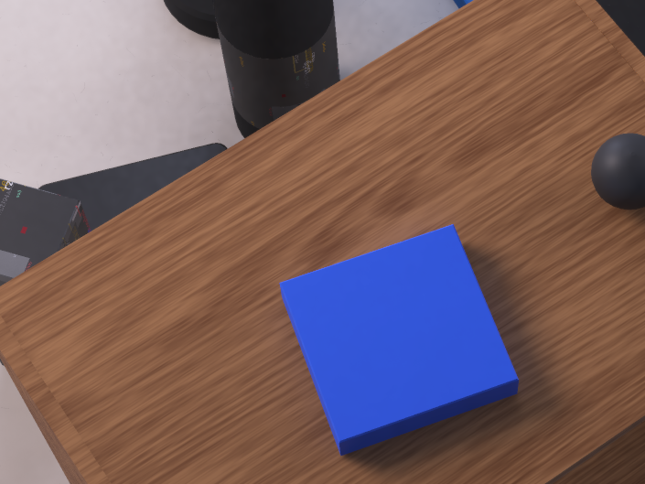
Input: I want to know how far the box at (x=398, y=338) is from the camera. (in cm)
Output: The camera is 102.4 centimeters from the box at (x=398, y=338).
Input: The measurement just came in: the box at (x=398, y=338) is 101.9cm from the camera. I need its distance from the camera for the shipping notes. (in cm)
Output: The stated value is 101.9 centimeters.
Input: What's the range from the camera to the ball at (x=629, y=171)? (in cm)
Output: The depth is 103.4 centimeters.
